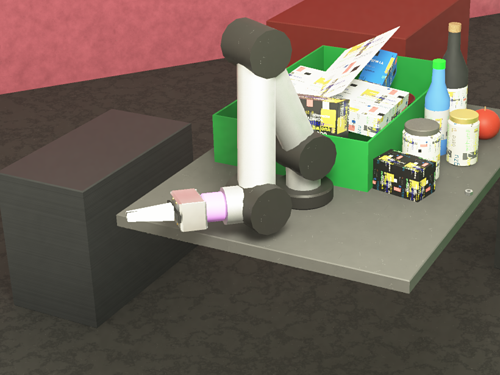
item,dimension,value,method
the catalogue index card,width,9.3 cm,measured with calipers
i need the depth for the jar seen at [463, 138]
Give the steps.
True size ~ 7.2 cm
Edges: (447, 137), (478, 138)
Size in the image = sqrt((478 - 447)**2 + (138 - 137)**2) = 31 px
Focal length ~ 1070 px
Distance = focal length * true size / size in the image = 1070 * 7.2 / 31 = 248.5 cm
